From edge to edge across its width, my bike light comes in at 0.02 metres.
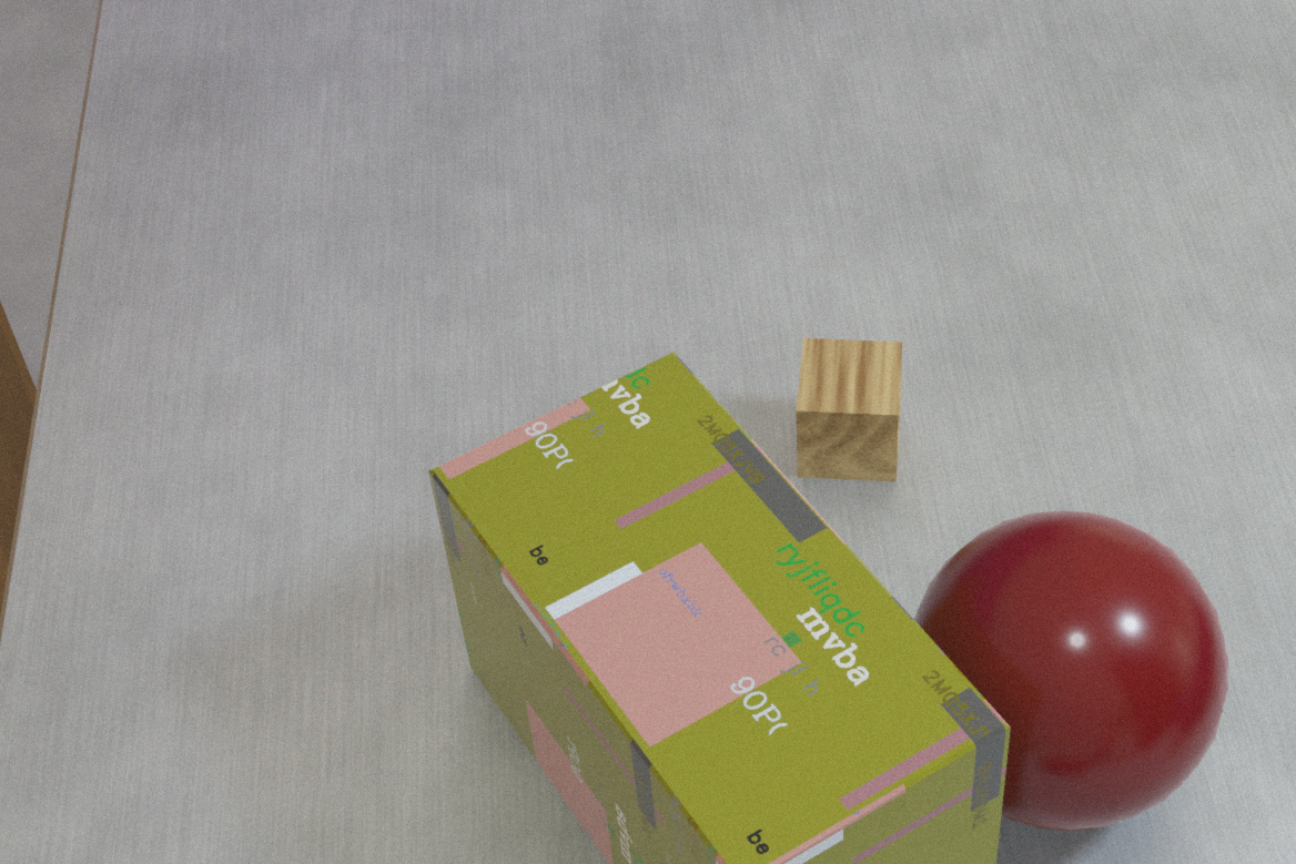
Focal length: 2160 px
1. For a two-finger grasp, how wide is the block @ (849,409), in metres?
0.026
